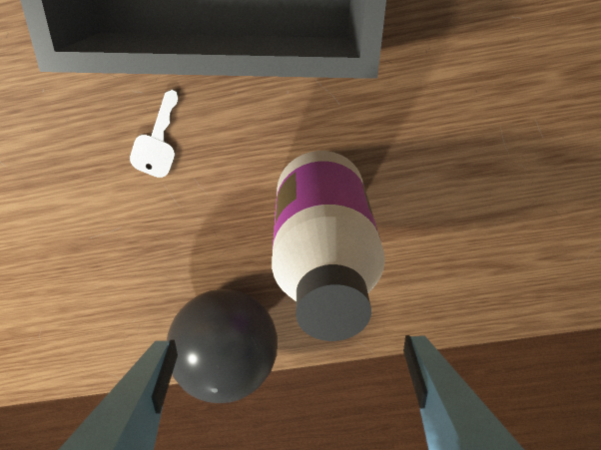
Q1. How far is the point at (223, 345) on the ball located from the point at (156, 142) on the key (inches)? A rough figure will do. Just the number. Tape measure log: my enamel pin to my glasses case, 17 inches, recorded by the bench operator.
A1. 5

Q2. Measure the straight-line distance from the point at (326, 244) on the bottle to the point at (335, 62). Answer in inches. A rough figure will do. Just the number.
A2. 3

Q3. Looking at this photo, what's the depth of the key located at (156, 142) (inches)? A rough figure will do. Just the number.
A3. 10

